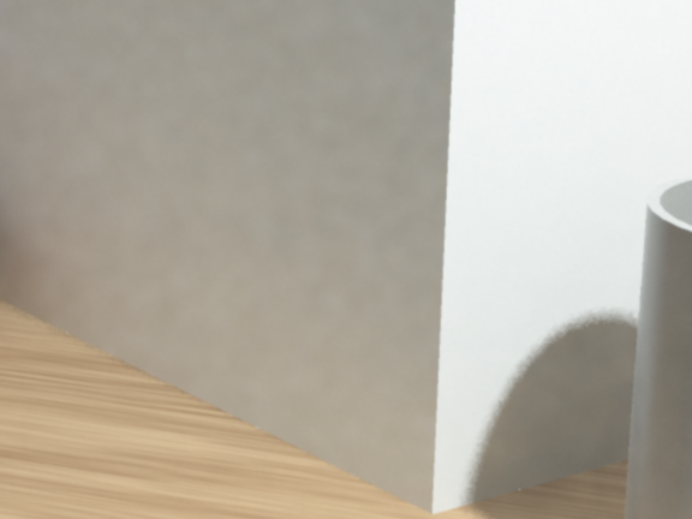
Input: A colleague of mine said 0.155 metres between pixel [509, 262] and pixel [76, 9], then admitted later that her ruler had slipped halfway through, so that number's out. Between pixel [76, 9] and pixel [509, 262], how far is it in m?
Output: The distance is about 0.186 metres.
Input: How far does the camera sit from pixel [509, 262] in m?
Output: I'd say 0.564 metres.
